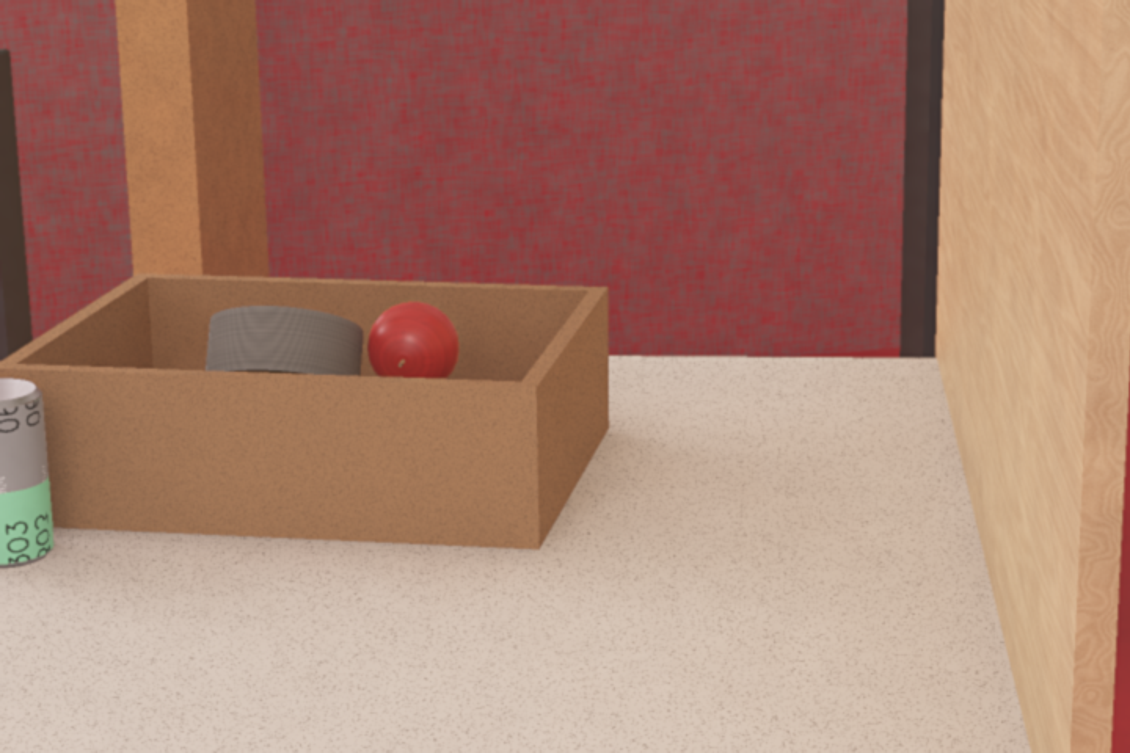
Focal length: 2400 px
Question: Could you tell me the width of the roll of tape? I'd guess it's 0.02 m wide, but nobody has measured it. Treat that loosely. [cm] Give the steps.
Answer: Distance ~ 173.9 cm
Opposite edges: (284, 371), (286, 307)
Size in the image = sqrt((286 - 284)**2 + (371 - 307)**2) = 64 px
Physical size = distance * size in the image / focal length = 173.9 * 64 / 2400 = 4.6 cm
